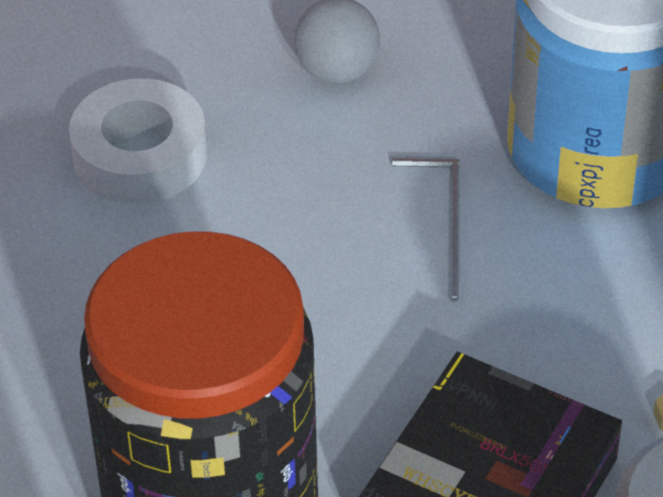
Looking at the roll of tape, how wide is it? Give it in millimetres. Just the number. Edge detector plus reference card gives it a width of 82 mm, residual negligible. 82
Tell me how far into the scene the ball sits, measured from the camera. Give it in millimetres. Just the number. 1411
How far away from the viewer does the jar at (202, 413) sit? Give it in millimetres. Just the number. 1043
